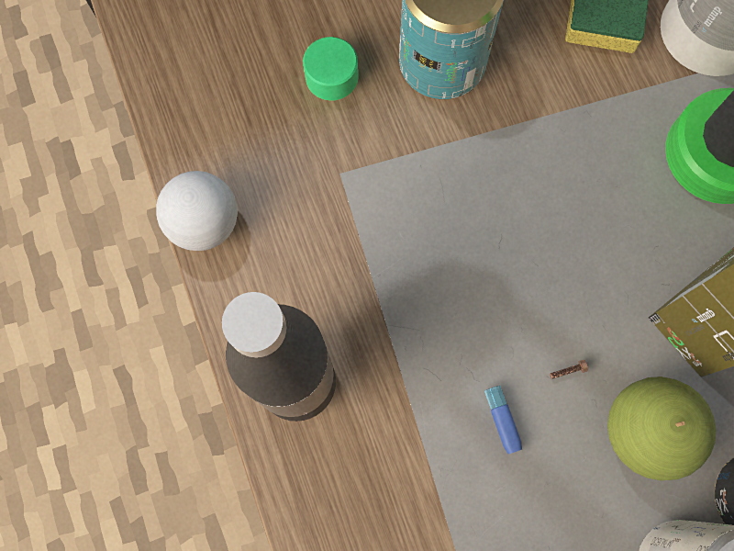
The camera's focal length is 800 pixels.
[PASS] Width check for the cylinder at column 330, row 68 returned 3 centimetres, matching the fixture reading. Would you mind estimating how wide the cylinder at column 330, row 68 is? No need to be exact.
3 centimetres

